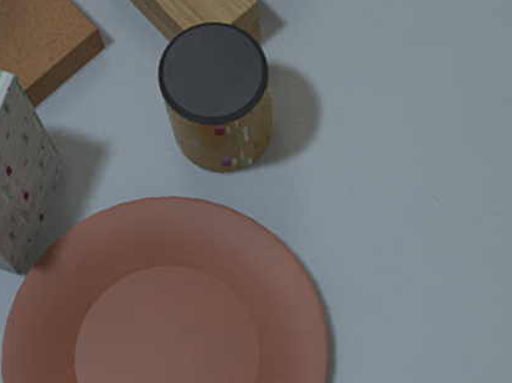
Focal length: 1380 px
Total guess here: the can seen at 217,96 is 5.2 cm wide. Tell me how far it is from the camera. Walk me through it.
Real span ~ 7.0 cm
Edges: (168, 111), (269, 82)
Span in the image = sqrt((269 - 168)**2 + (111 - 82)**2) = 105 px
Distance from the camera = focal length * real span / span in the image = 1380 * 7.0 / 105 = 92.0 cm
